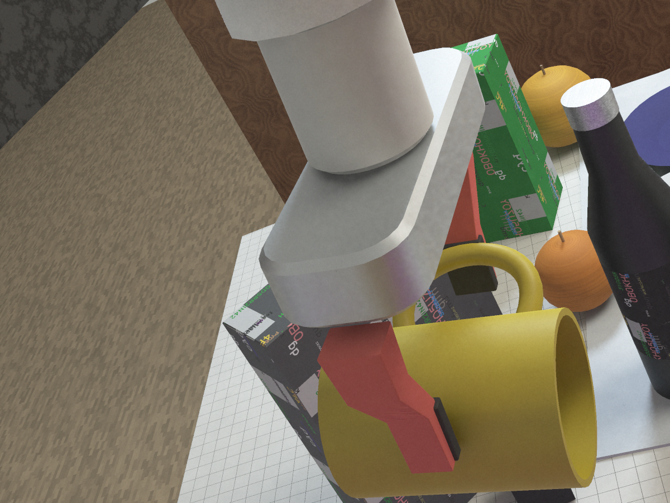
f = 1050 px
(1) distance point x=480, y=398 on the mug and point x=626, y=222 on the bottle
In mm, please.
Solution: approximately 283 millimetres
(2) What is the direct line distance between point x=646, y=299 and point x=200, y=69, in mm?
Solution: approximately 3675 millimetres
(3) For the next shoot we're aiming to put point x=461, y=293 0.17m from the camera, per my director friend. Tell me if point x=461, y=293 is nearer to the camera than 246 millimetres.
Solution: no
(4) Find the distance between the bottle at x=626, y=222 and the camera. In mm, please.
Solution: approximately 641 millimetres
